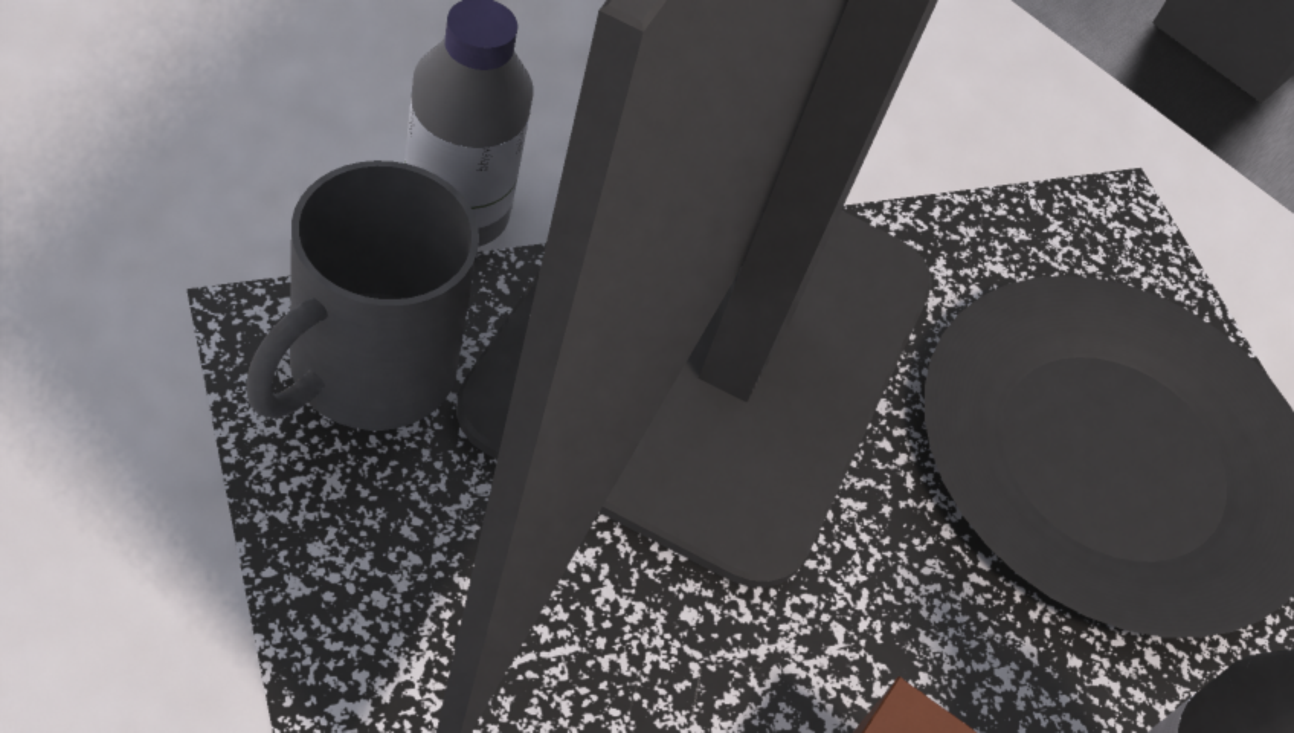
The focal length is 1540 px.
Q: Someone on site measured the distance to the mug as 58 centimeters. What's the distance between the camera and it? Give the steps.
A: Distance from the camera ≈ 58.0 cm (given)
There's nothing to calculate: the depth is 58.0 cm.
